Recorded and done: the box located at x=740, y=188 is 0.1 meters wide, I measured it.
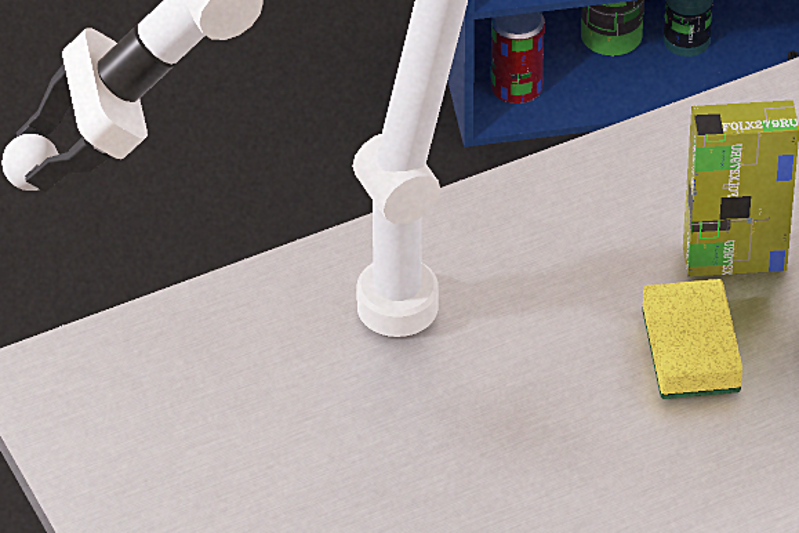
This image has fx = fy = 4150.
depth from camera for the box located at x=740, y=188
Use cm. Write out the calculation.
Actual size: about 10.0 cm, as given
Endpoints: (687, 184), (792, 191)
Size in pixels = sqrt((792 - 687)^2 + (191 - 184)^2) = 105 px
Depth = focal length * actual size / size in pixels = 4150 * 10.0 / 105 = 395.2 cm
